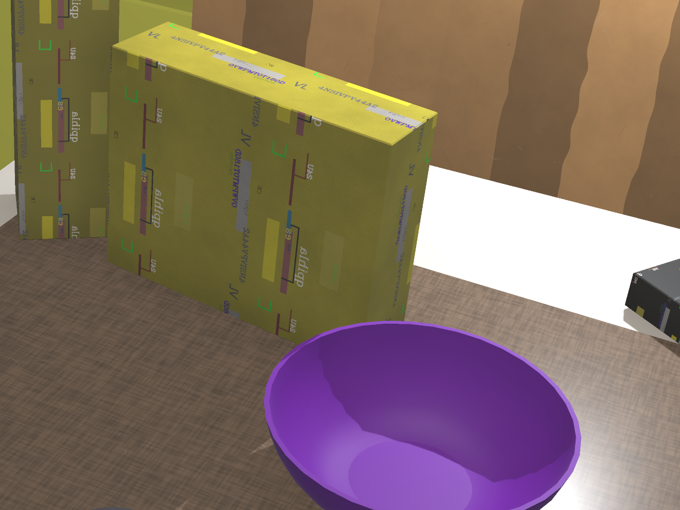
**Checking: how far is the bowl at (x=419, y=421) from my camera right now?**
Around 79 cm.

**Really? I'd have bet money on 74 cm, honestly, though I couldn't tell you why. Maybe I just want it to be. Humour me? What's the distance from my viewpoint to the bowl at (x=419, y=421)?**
79 cm from the camera.

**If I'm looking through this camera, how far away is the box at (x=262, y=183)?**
Somewhere near 81 cm.

